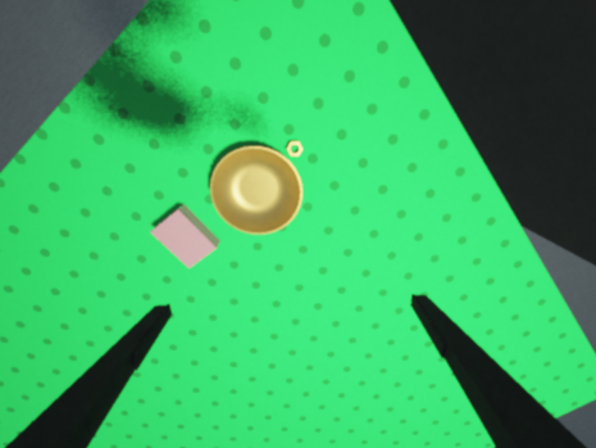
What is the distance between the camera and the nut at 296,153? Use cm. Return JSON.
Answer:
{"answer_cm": 39.8}
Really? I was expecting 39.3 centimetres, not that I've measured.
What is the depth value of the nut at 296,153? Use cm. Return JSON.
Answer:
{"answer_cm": 39.8}
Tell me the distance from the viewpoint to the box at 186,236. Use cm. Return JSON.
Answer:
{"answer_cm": 42.9}
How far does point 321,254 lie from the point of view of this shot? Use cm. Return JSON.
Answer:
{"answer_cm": 47.4}
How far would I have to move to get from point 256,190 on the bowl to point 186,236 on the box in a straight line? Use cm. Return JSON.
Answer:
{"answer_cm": 12.6}
